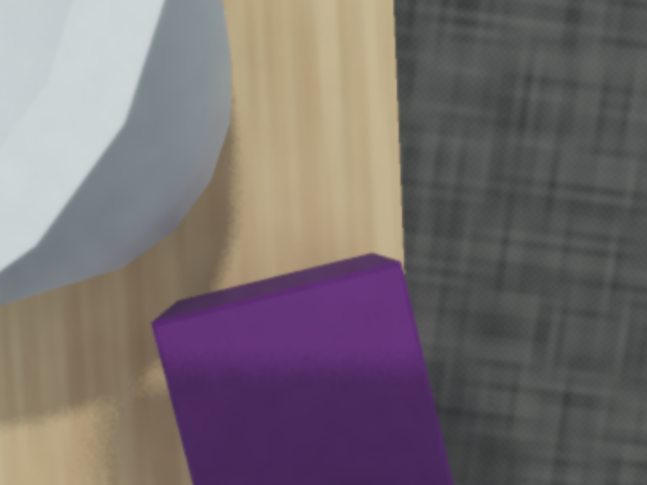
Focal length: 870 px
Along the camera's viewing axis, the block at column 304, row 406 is 12 centimeters out.
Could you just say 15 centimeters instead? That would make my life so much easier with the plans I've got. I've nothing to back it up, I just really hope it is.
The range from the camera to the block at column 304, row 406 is 12 centimeters.
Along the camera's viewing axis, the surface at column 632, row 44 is 16 centimeters out.
